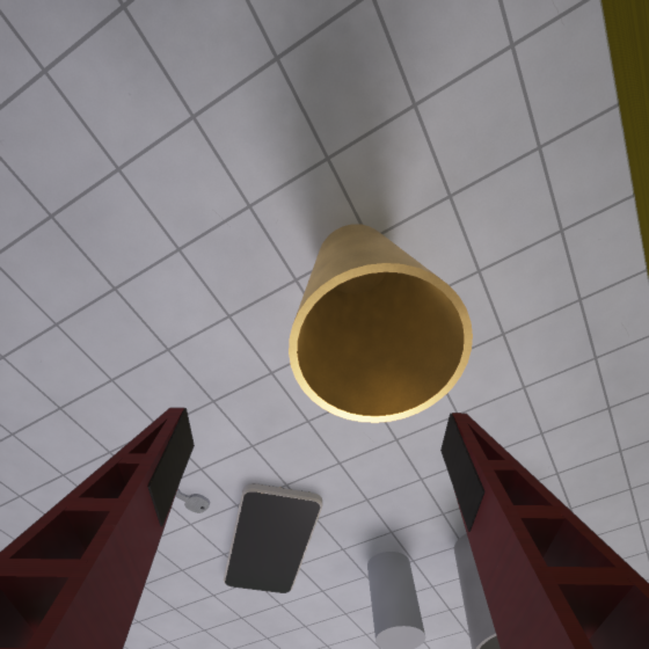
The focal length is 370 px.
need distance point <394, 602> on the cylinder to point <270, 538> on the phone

Around 123 millimetres

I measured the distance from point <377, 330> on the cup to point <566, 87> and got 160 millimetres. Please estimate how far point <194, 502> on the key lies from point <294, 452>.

Around 107 millimetres

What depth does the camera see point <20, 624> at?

Around 76 millimetres

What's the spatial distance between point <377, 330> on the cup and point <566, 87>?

160 millimetres

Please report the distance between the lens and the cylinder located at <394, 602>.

Around 328 millimetres

